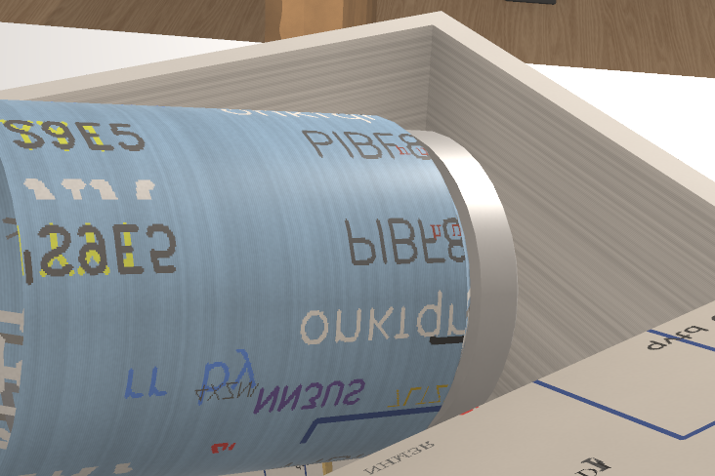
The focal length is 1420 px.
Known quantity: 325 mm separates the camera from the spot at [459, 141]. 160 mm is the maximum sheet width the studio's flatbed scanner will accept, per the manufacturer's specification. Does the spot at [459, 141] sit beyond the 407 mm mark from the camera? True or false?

false

